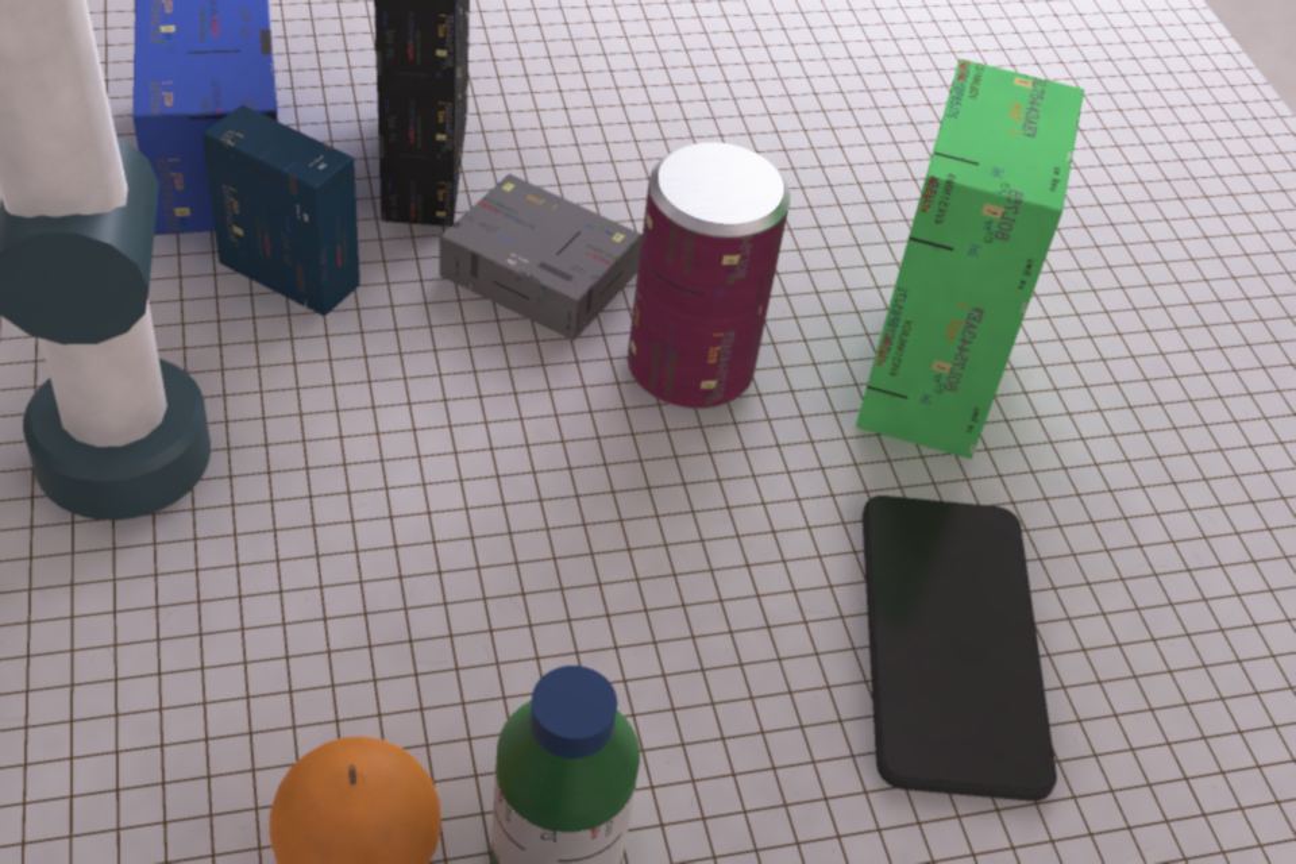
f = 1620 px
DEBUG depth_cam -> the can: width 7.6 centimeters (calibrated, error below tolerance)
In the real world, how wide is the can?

7.6 centimeters

